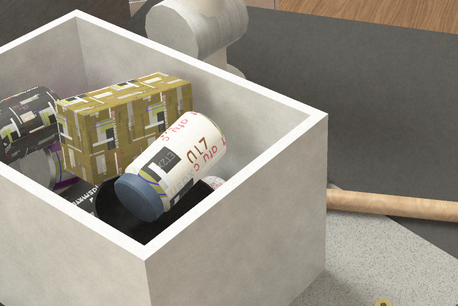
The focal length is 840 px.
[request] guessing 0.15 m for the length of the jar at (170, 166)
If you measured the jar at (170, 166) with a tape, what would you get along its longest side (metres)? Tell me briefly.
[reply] around 0.122 m
